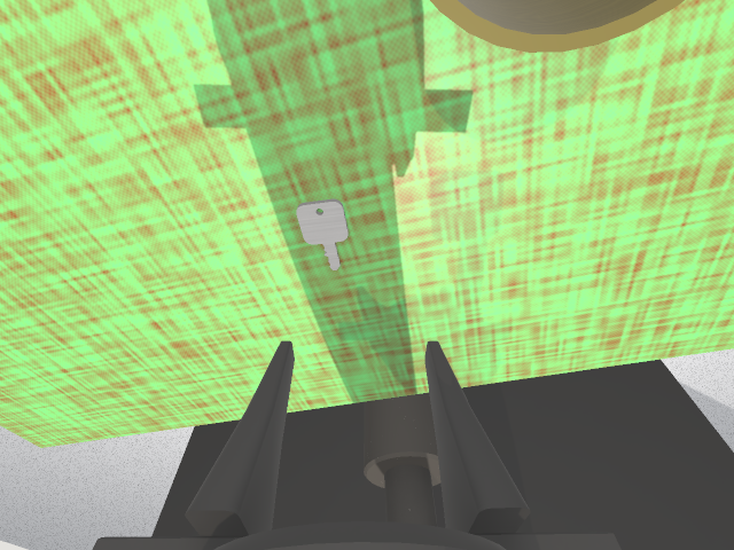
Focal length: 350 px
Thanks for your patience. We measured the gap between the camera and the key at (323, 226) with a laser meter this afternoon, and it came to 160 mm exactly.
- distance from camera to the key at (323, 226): 160 mm
